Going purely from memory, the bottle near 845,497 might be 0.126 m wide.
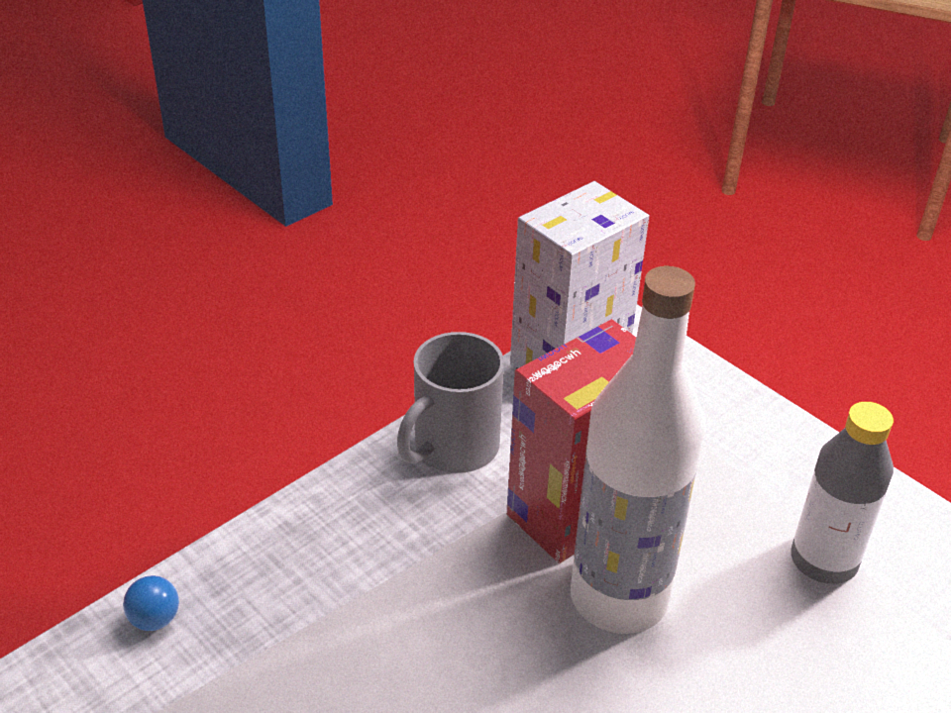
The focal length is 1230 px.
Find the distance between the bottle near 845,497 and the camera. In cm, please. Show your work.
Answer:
Actual size ~ 5.2 cm
Edge pixels: (810, 480), (881, 504)
Apparent size = sqrt((881 - 810)**2 + (504 - 480)**2) = 75 px
Depth = focal length * actual size / apparent size = 1230 * 5.2 / 75 = 85.3 cm
